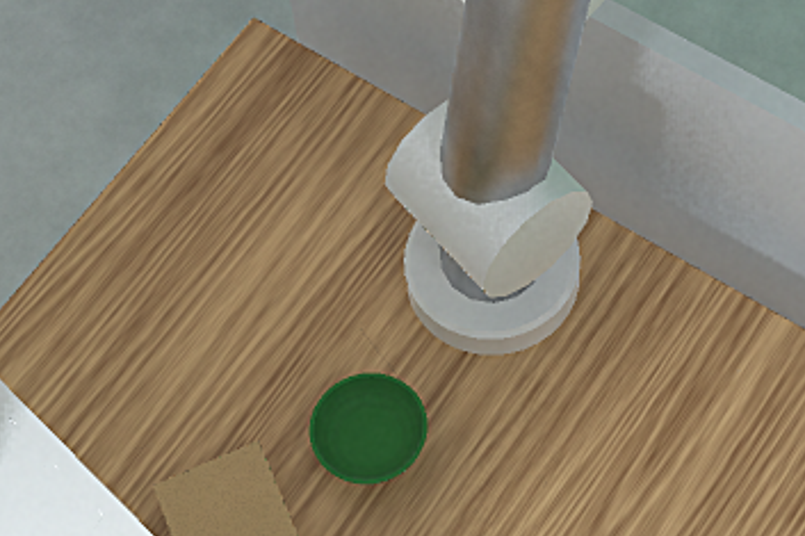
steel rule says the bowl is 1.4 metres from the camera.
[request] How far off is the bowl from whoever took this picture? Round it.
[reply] 1.4 metres.
